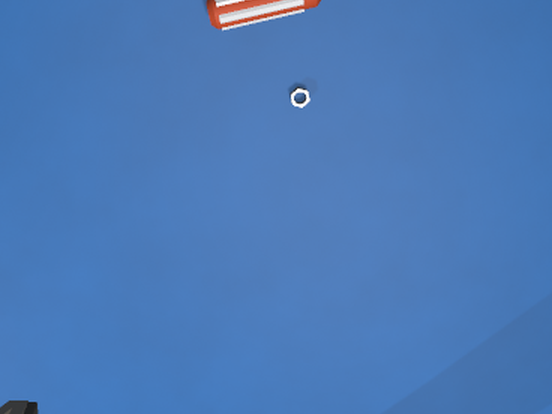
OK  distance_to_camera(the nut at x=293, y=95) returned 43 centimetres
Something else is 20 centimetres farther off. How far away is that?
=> It works out to 63 centimetres.
